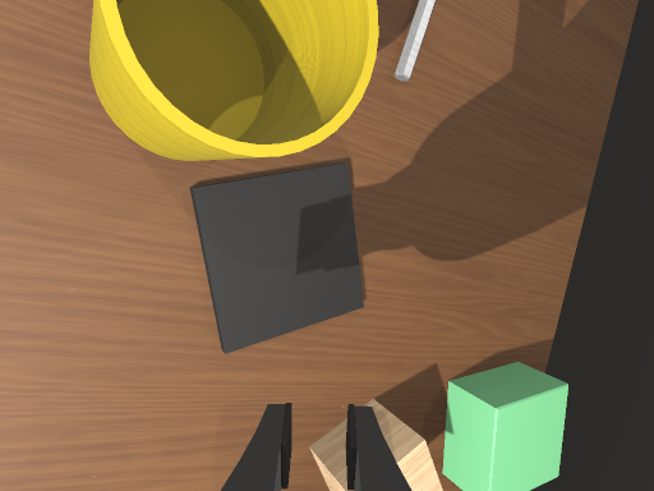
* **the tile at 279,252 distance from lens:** 7.8 in
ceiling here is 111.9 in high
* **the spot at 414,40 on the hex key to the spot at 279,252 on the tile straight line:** 4.7 in
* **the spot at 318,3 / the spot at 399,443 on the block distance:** 7.3 in
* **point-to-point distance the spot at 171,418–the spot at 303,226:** 3.9 in
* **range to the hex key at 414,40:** 8.3 in
